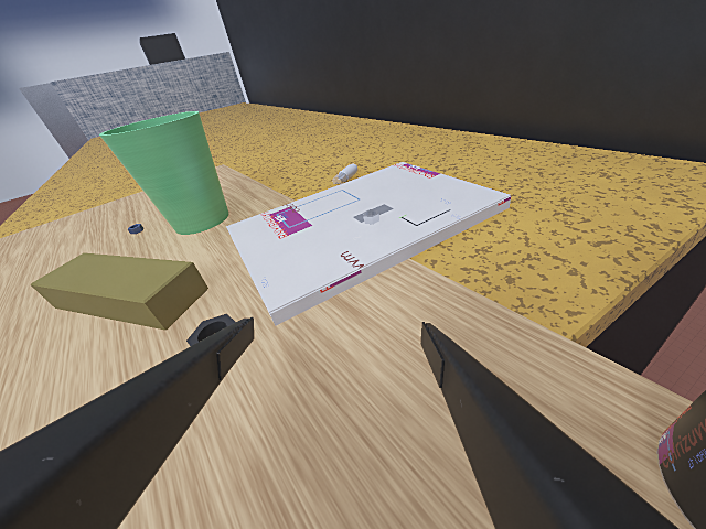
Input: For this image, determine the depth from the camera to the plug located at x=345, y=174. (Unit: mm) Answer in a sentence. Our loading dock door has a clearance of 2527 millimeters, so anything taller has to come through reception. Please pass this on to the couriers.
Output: Seen from the camera, the plug located at x=345, y=174 lies at a depth of 362 millimeters.
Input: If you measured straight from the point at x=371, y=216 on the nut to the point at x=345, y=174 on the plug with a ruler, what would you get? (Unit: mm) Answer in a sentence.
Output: The distance from the point at x=371, y=216 on the nut to the point at x=345, y=174 on the plug is 142 millimeters.
